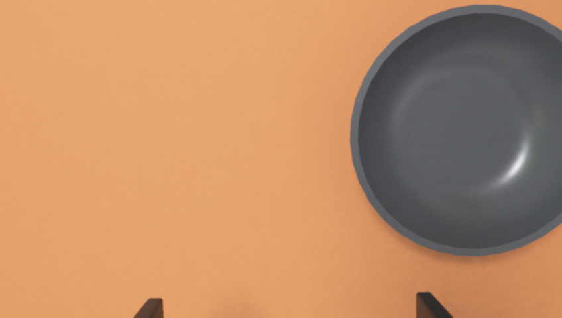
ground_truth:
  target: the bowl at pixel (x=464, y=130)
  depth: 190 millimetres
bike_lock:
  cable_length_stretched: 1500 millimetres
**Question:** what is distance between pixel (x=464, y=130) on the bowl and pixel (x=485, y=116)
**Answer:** Approximately 10 millimetres.

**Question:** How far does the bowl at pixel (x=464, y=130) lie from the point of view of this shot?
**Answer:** 190 millimetres.

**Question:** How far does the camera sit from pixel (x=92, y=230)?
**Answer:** Approximately 206 millimetres.

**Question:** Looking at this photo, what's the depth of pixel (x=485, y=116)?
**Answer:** Approximately 189 millimetres.

